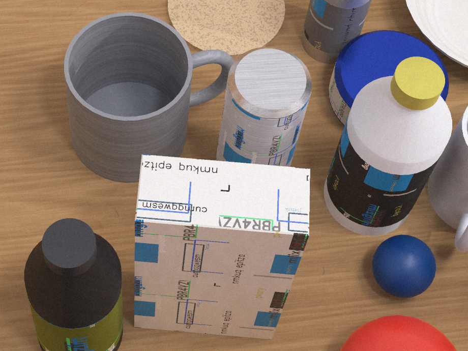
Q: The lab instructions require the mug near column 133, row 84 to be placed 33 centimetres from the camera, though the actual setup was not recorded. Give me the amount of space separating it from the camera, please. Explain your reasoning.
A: Actual size ~ 10.0 cm
Edges: (64, 65), (187, 126)
Apparent size = sqrt((187 - 64)**2 + (126 - 65)**2) = 137 px
Focal length ~ 1060 px
Distance = focal length * actual size / apparent size = 1060 * 10.0 / 137 = 77.4 cm
